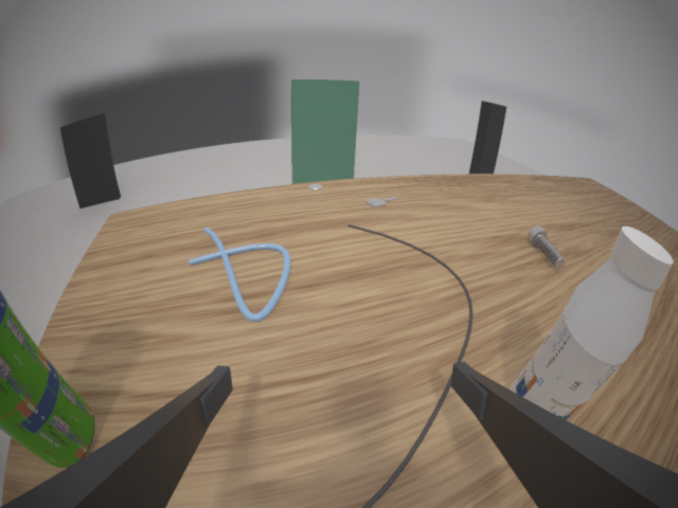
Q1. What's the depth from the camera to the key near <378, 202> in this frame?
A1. 38.2 centimeters.

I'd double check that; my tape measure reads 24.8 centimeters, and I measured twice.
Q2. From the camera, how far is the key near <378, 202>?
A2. 24.8 centimeters.

